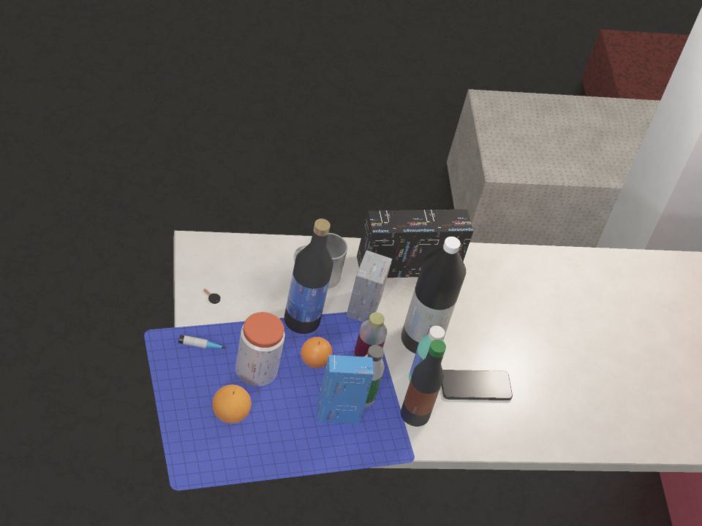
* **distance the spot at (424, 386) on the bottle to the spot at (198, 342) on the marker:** 0.5 metres
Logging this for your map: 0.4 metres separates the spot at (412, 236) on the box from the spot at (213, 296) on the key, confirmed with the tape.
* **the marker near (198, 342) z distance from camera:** 2.7 metres
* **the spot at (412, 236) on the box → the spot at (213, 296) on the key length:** 0.4 metres
